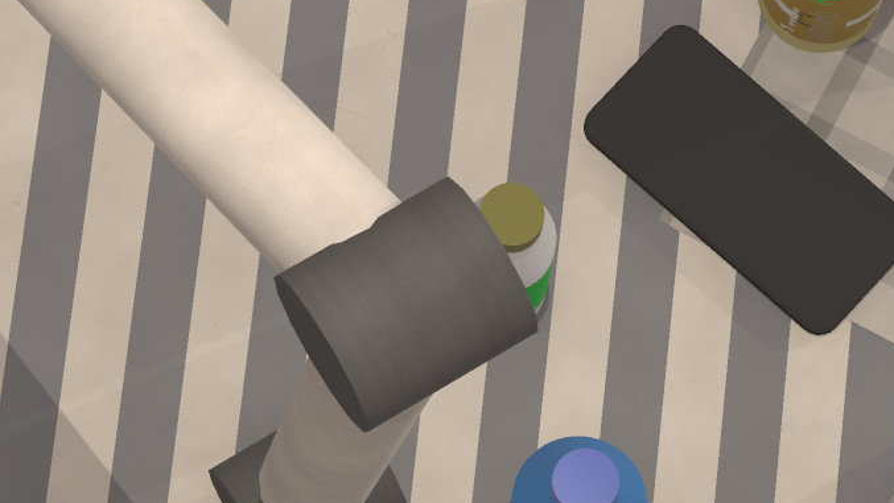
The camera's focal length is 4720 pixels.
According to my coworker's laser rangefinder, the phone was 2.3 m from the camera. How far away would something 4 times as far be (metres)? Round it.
It works out to 9.2 m.
